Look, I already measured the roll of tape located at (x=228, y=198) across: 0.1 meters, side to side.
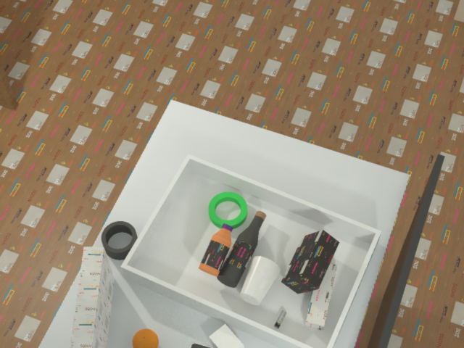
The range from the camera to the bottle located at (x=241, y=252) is 2 meters.
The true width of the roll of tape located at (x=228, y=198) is 0.1 meters.
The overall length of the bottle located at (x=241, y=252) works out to 0.2 meters.
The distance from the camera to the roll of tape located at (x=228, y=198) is 2.1 meters.
